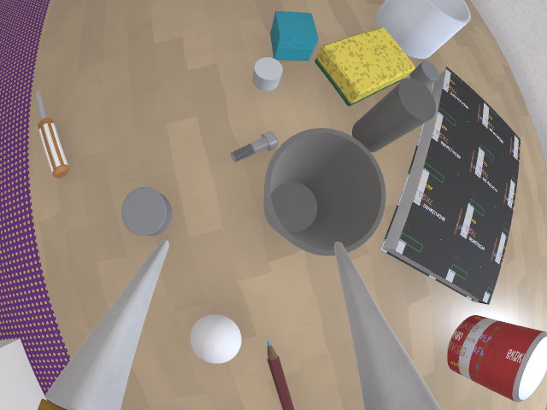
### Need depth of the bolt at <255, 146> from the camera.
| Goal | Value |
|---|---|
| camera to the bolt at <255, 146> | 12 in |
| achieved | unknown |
8.7 in

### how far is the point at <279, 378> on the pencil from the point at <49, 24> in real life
18.9 in

